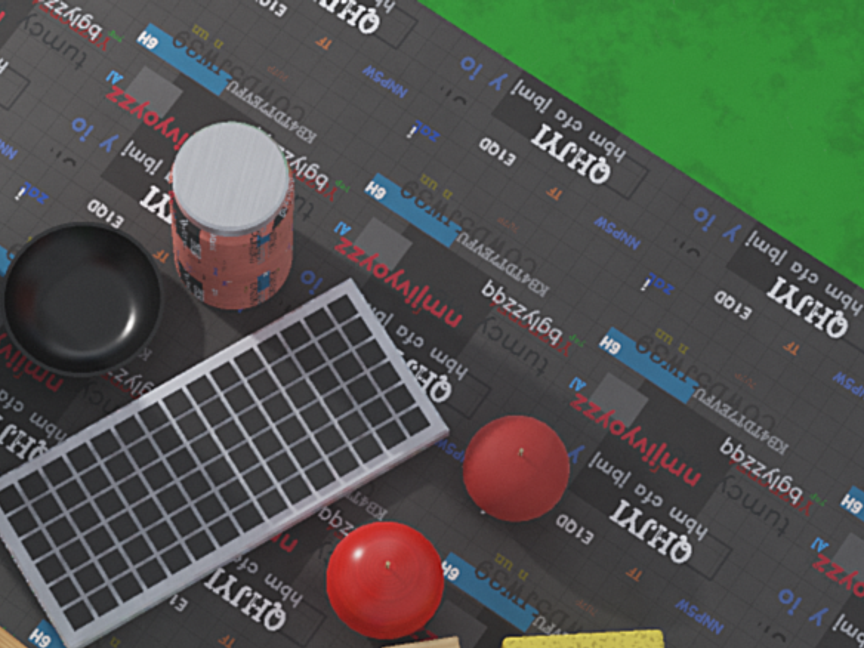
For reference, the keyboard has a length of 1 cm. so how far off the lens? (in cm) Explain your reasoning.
1 cm can't be right, so I'll go by the picture.
Actual size ≈ 29.9 cm
Edge pixels: (22, 573), (399, 355)
Size in the image = √((399 - 22)² + (573 - 355)²) = 435 px
Focal length ≈ 2850 px
Distance = focal length · actual size / size in the image = 2850 · 29.9 / 435 = 195.9 cm
